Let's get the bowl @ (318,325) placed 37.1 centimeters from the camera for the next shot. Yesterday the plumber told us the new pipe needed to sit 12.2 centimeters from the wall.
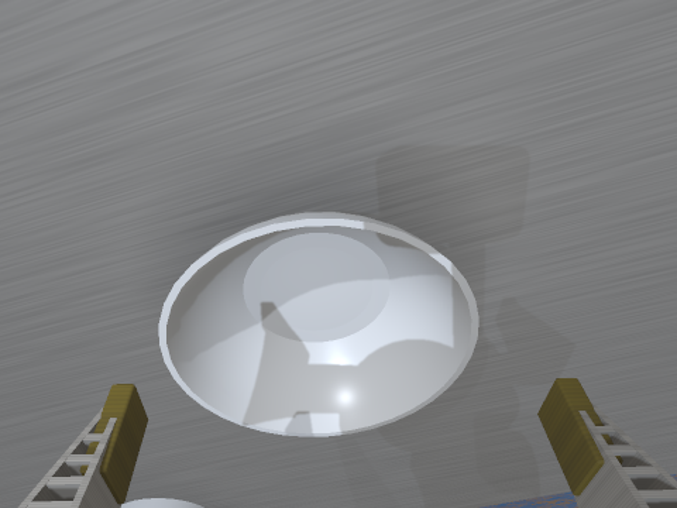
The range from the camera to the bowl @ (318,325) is 24 centimeters.
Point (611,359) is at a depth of 28 centimeters.
